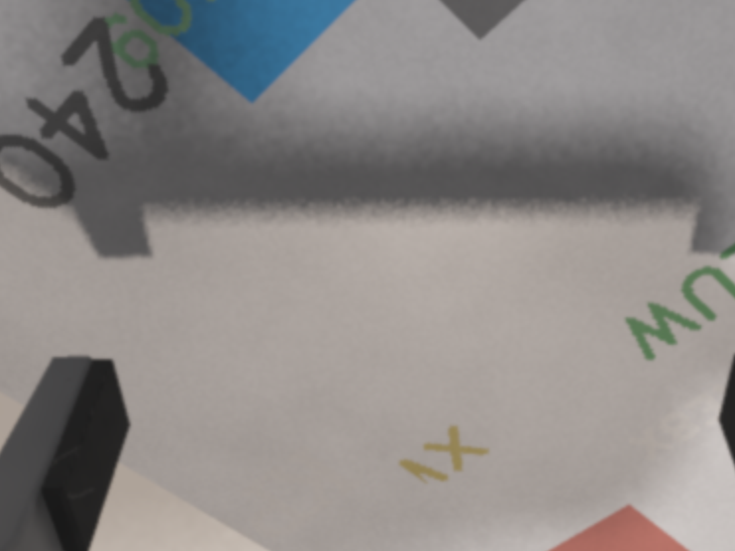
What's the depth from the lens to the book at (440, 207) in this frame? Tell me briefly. Depth: 0.123 m.
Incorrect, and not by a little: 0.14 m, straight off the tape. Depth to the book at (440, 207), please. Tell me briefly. The stated value is 0.14 m.
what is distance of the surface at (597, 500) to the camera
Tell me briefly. 0.177 m.
